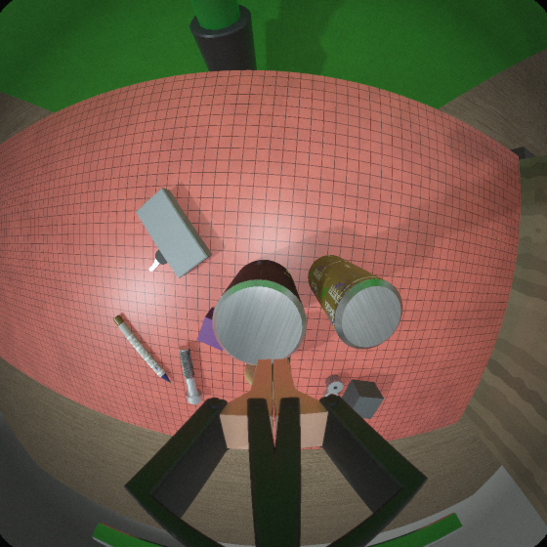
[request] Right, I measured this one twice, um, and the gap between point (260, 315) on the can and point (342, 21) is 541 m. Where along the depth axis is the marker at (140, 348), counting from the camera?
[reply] Roughly 289 millimeters from the viewpoint.
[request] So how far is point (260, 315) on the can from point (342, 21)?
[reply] 541 m can't be right. It looks like about 541 millimeters.
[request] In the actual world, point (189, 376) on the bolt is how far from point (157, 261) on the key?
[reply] 161 millimeters
